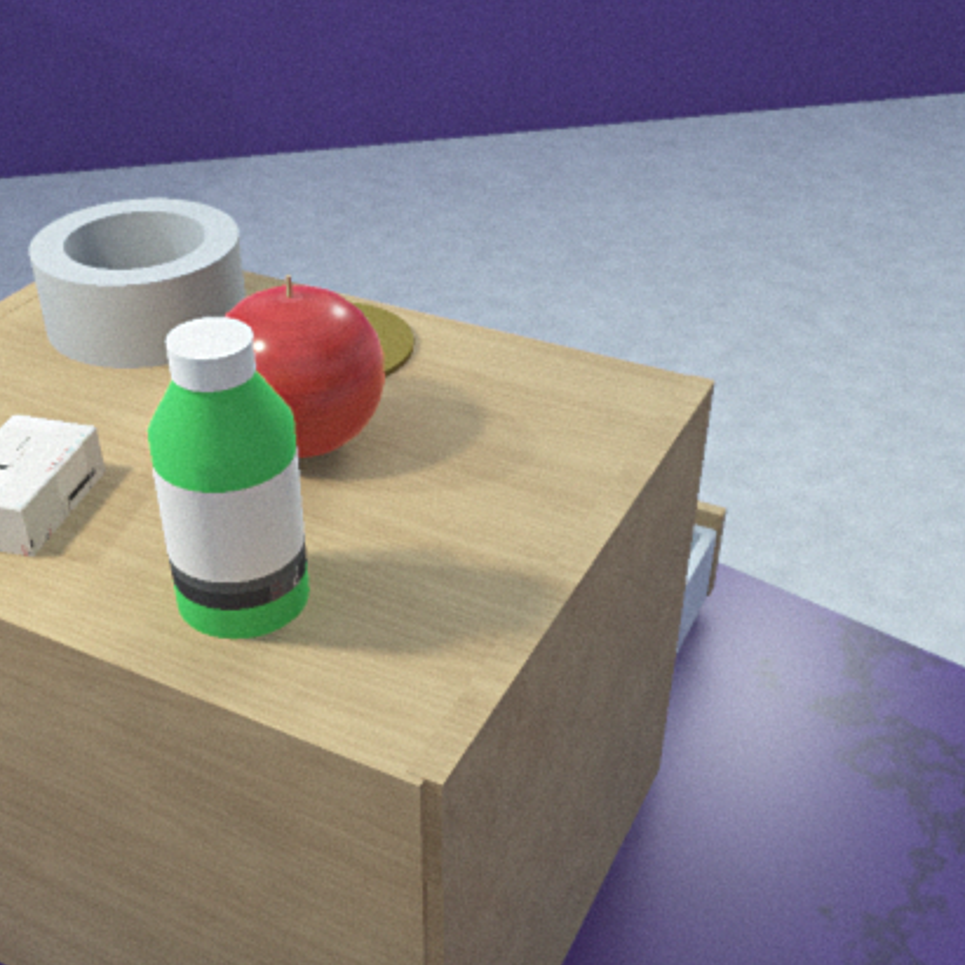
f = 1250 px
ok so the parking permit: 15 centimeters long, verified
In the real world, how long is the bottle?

close to 12.3 centimeters

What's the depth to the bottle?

Its depth is about 44.5 centimeters.

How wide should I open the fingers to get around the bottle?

5.1 centimeters, roughly.

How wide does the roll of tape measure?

The roll of tape: about 10.4 centimeters.

